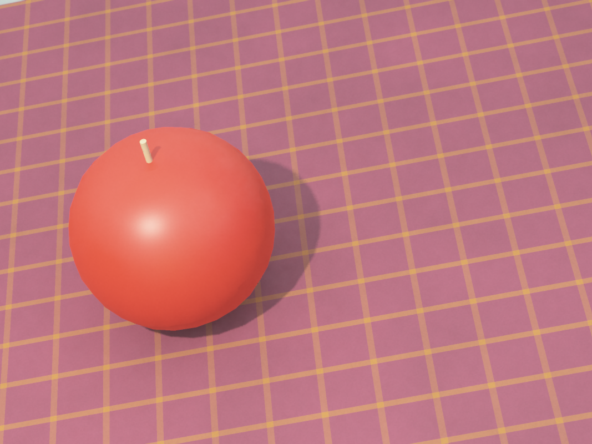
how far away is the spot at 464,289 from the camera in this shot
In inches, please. 23.9
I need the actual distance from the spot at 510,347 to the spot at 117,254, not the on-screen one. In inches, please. 6
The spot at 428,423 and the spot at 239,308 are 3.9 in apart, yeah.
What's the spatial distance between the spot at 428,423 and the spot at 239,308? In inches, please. 3.9
